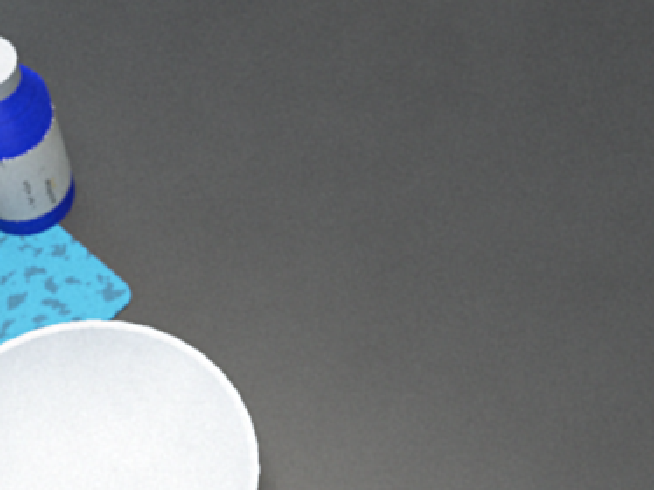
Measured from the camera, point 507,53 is 136 cm away.
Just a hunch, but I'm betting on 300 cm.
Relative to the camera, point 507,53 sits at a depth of 136 cm.
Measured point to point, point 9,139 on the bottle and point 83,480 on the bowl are 16.6 cm apart.
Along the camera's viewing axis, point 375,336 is 127.8 cm out.
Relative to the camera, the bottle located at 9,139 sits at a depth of 125.1 cm.
